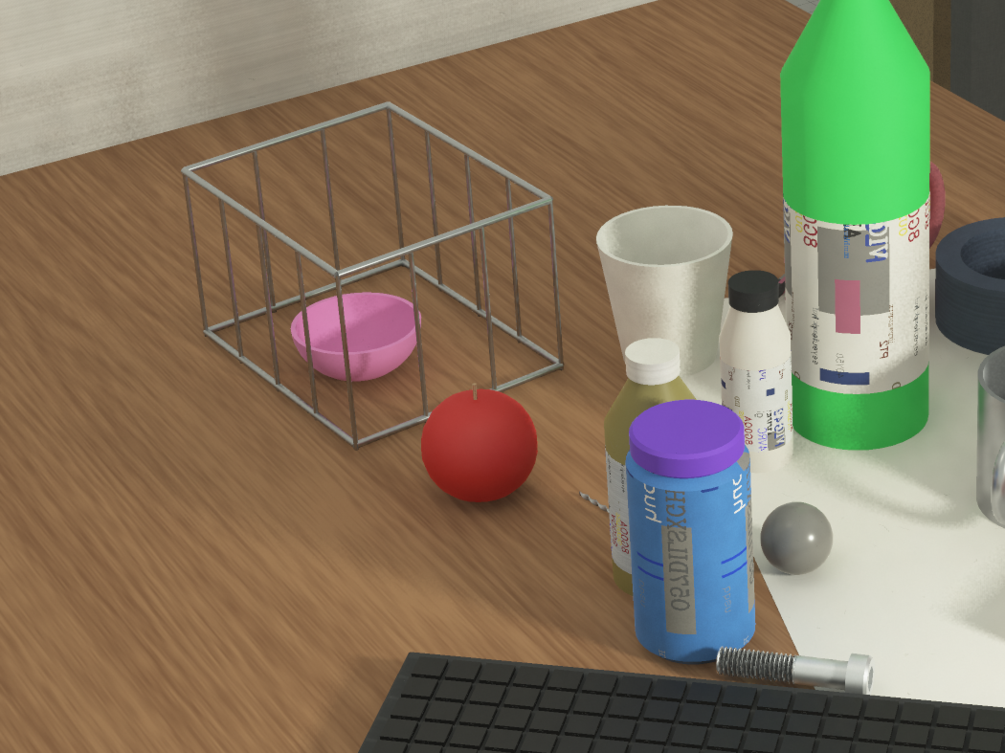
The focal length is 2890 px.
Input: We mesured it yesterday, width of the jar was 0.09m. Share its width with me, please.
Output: 0.09m
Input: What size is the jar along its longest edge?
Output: about 0.2m
